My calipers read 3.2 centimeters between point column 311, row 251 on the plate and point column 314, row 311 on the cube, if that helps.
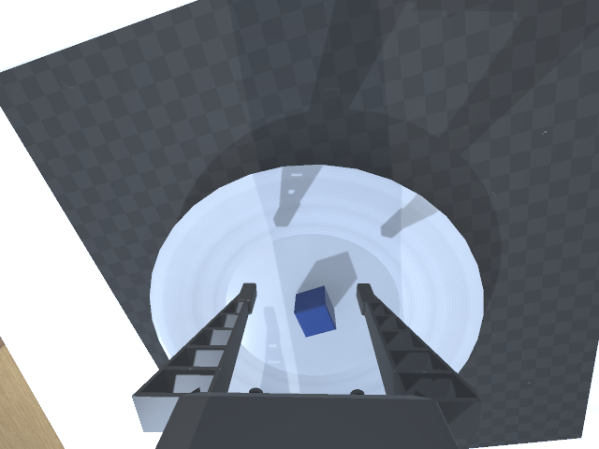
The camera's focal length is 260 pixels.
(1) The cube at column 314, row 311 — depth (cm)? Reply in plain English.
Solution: The depth is 13.9 centimeters.
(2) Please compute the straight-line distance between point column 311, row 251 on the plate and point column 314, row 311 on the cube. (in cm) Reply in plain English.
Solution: The answer is 3.2 centimeters.
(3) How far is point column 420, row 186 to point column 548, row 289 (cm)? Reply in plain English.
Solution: Straight line: 10 centimeters.
